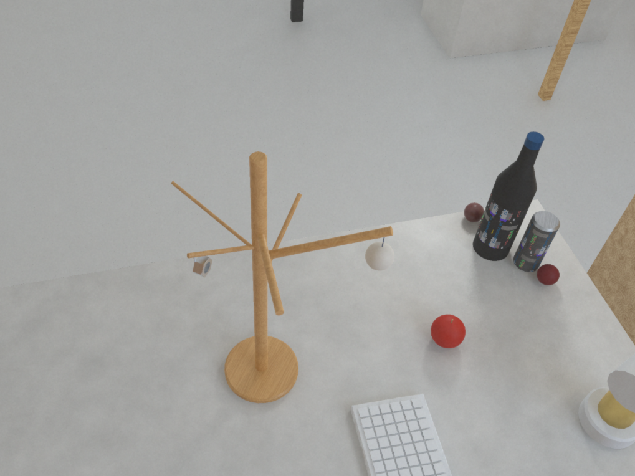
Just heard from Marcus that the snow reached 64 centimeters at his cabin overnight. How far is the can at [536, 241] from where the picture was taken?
127 centimeters

